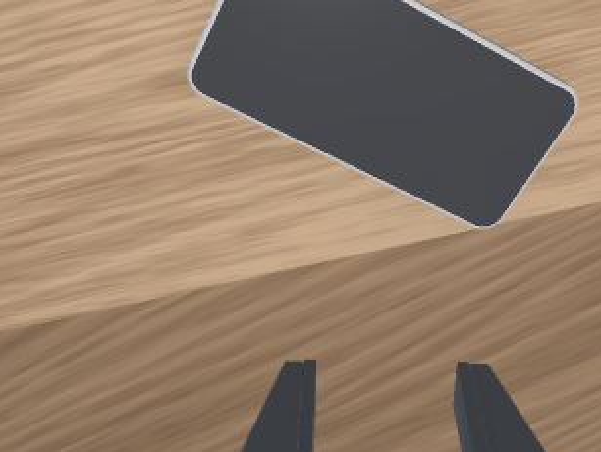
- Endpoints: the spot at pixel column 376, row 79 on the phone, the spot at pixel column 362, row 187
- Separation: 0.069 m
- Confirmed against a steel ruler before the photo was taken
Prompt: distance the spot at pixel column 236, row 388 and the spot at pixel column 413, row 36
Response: 0.261 m

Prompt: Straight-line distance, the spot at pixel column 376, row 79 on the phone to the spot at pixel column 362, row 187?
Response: 0.069 m

